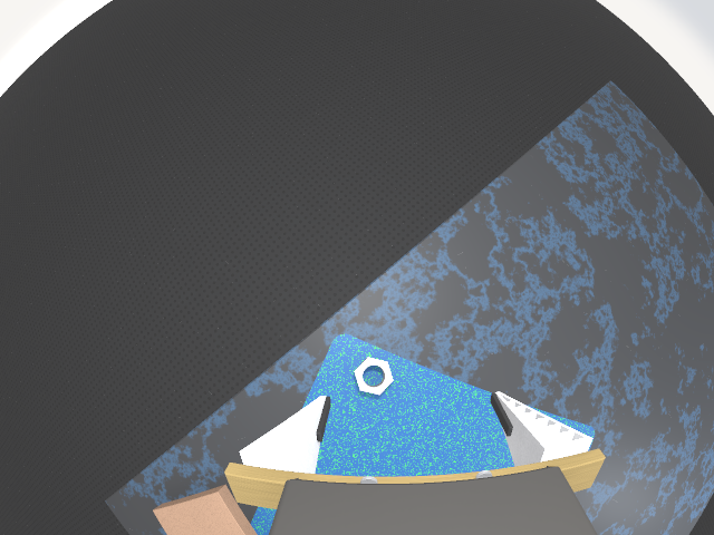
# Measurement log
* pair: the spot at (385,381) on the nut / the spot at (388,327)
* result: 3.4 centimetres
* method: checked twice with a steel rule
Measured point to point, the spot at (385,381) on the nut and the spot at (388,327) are 3.4 centimetres apart.
